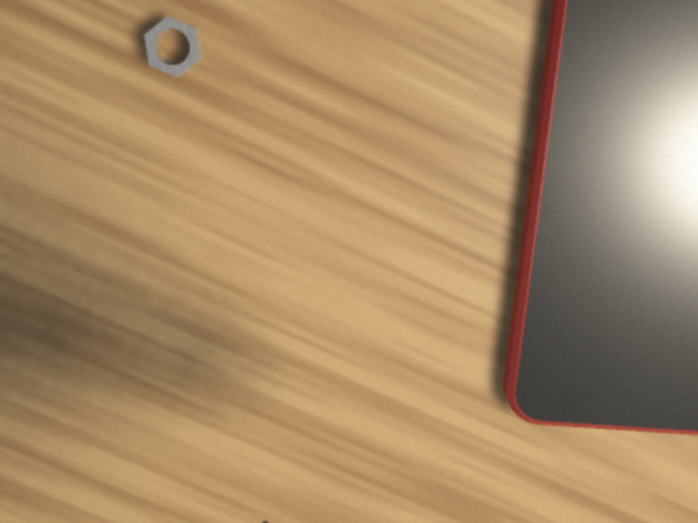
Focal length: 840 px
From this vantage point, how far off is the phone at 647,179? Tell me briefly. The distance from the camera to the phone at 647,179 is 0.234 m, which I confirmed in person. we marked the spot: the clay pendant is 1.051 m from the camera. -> From what you told me, 0.234 m.
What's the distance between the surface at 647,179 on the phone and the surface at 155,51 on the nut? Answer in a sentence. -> I get 0.139 m.
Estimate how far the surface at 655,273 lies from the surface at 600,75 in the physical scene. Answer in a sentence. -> I get 0.059 m.
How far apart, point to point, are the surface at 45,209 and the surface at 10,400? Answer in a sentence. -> I get 0.062 m.
